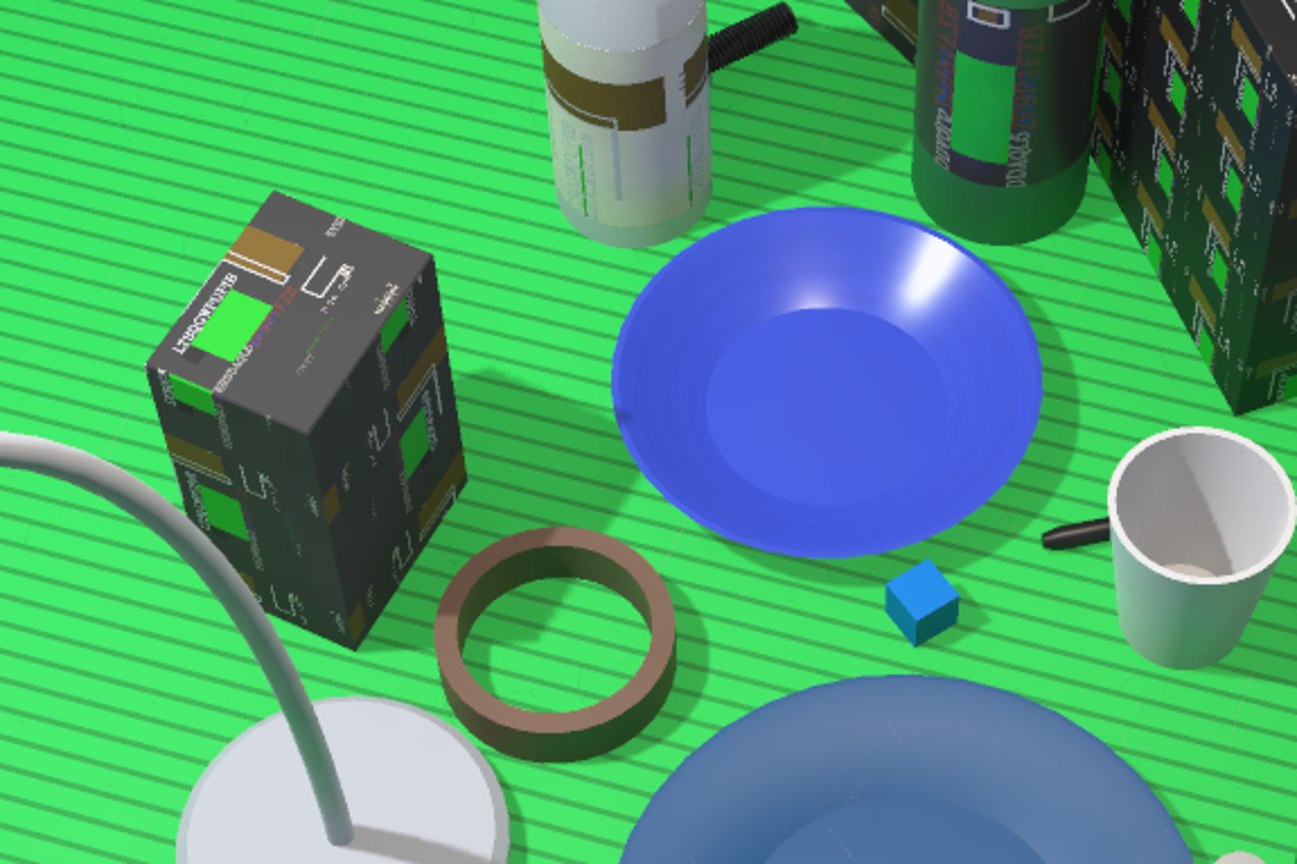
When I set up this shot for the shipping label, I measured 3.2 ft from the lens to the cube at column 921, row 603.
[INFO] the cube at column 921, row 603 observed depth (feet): 3.2
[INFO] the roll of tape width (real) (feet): 0.2
